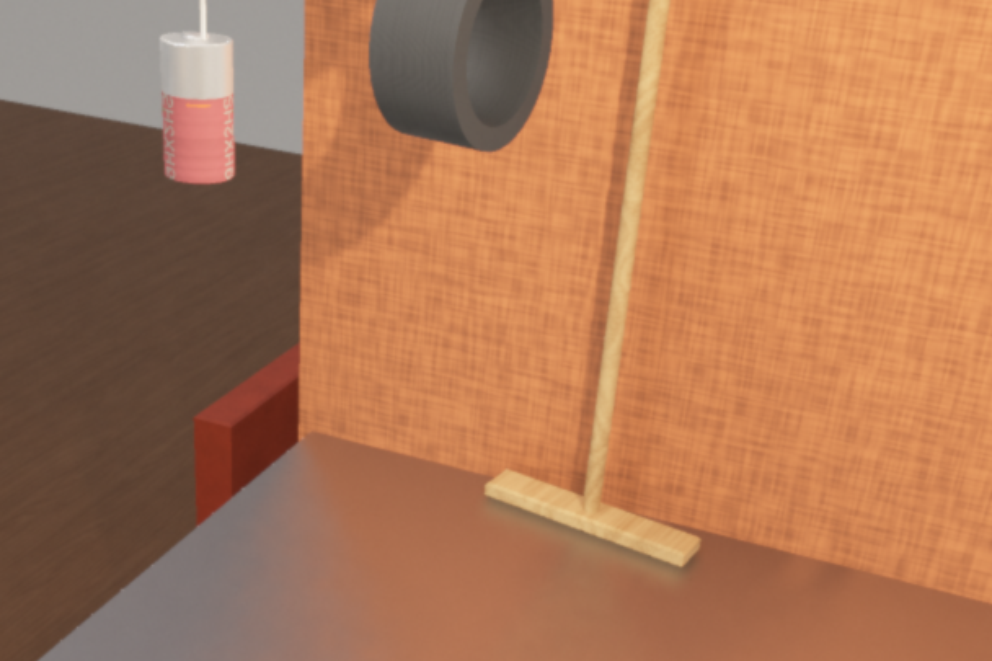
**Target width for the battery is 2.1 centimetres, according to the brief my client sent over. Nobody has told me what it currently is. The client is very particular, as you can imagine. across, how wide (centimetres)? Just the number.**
2.5

